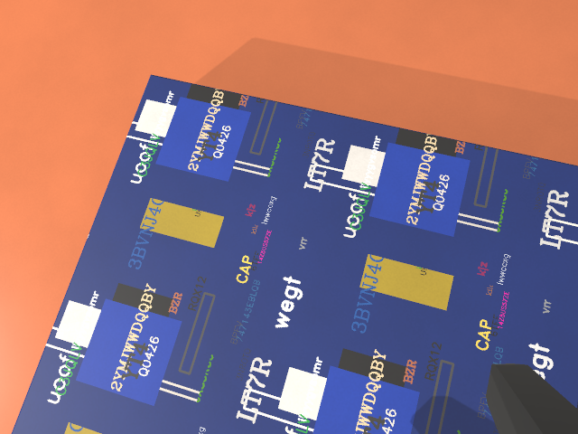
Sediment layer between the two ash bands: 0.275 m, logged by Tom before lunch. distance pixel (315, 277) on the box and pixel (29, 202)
around 0.145 m
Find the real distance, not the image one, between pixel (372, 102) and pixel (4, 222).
around 0.182 m
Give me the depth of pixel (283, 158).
around 0.236 m
